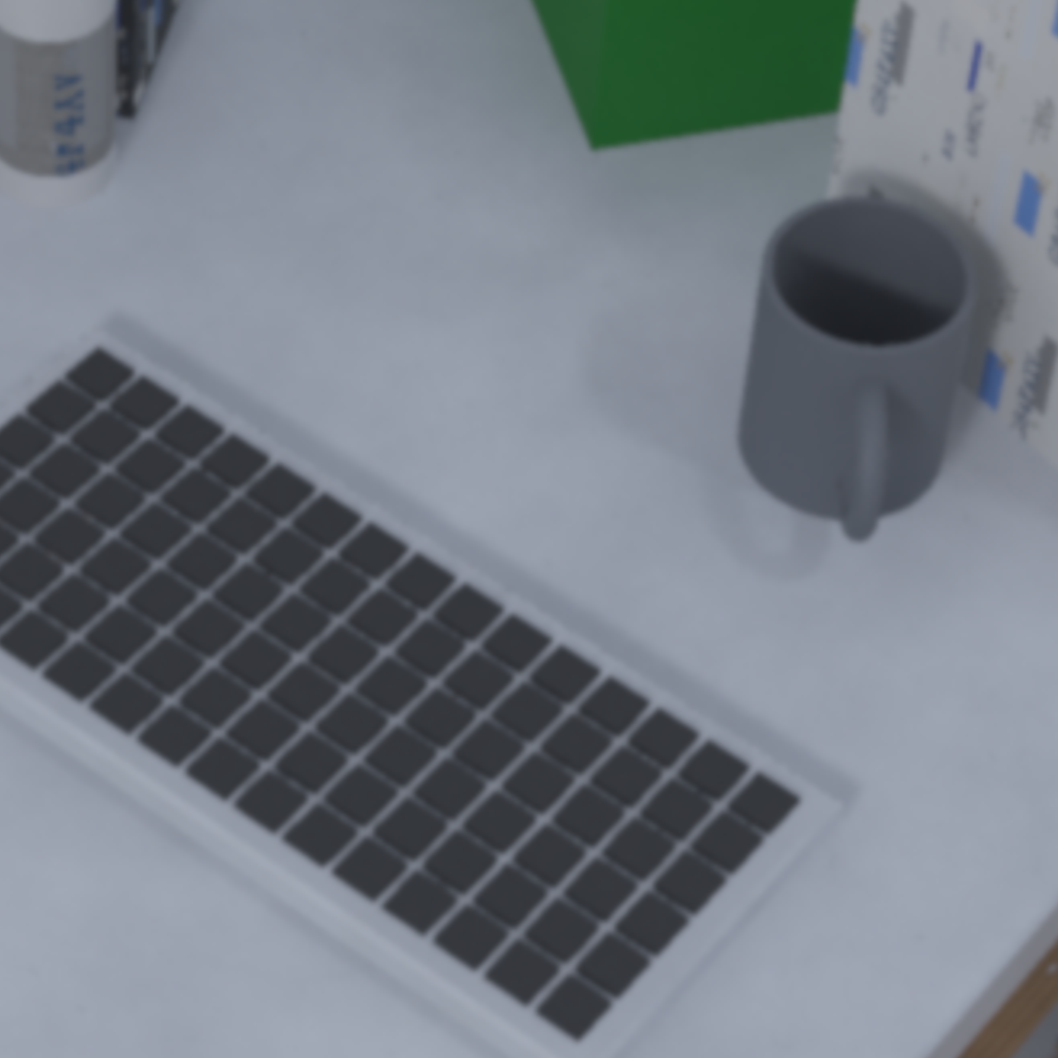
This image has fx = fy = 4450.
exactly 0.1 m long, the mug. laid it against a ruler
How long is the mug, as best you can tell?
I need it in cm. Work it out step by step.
Actual span ~ 10.0 cm (your figure)
No estimate is needed, so the answer is 10.0 cm.
